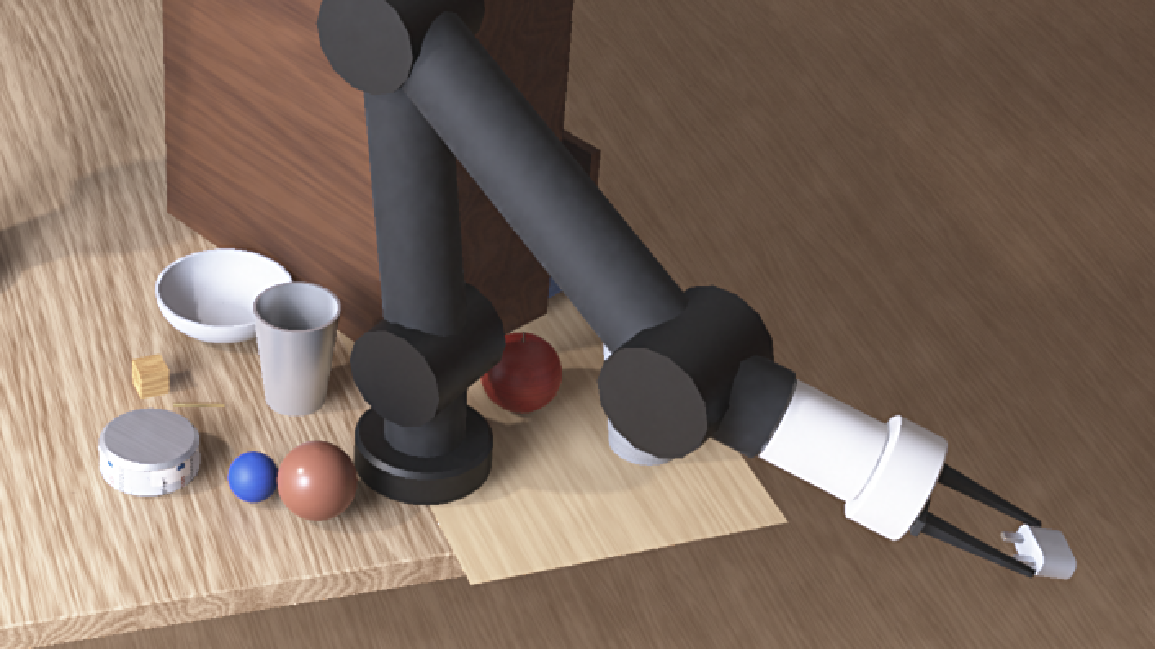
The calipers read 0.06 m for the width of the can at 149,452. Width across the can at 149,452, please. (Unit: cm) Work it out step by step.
Real size ≈ 6.0 cm (your figure)
There's nothing to calculate: the width is 6.0 cm.
